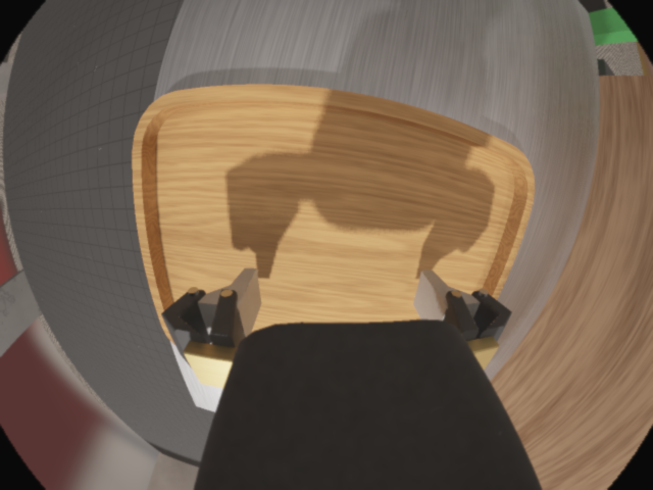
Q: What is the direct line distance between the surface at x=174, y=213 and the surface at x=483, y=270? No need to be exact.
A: roughly 0.18 metres
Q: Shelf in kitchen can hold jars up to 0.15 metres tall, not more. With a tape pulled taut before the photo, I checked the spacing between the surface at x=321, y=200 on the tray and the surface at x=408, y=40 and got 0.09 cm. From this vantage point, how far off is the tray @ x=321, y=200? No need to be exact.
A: roughly 0.1 metres
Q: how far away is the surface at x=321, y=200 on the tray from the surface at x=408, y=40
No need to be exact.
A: About 0.09 metres, going by the photo. Is 0.09 cm a typo?
